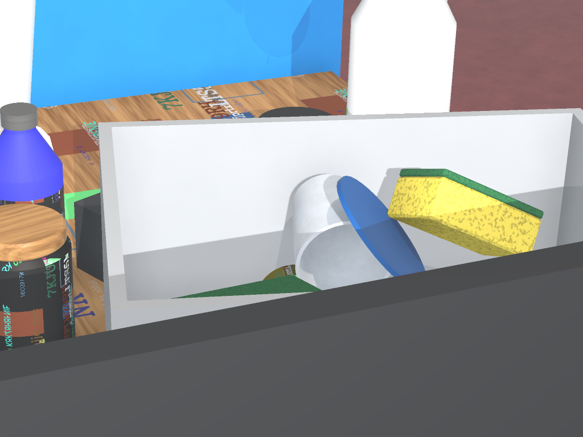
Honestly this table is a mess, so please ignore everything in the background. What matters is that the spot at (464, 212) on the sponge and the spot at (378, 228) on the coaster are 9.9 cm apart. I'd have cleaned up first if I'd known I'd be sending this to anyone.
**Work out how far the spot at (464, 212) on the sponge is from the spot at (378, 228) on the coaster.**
9.9 cm

